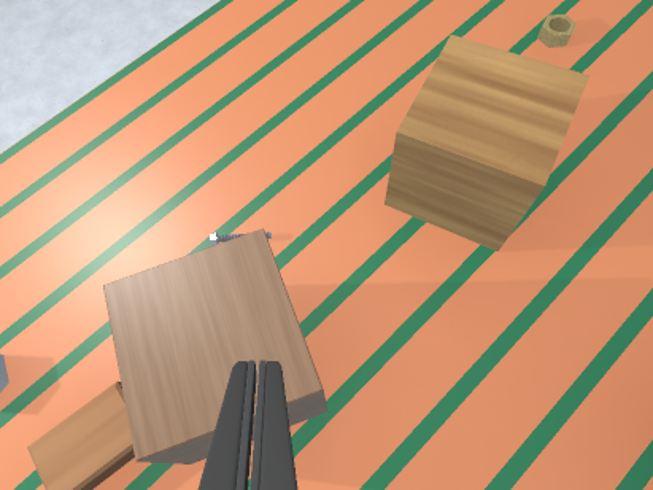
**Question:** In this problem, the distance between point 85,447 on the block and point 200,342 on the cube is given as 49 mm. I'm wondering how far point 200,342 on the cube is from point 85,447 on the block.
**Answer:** 49 mm

